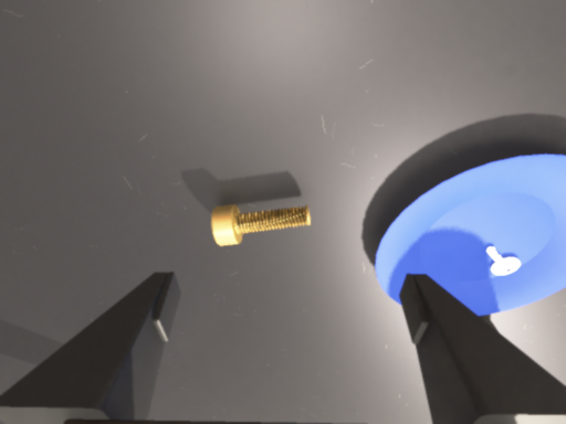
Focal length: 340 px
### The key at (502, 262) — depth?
Roughly 298 millimeters

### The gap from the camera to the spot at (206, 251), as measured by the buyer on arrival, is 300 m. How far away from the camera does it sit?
I think there's been a mix-up: it looks like 305 millimeters, not 300 m.

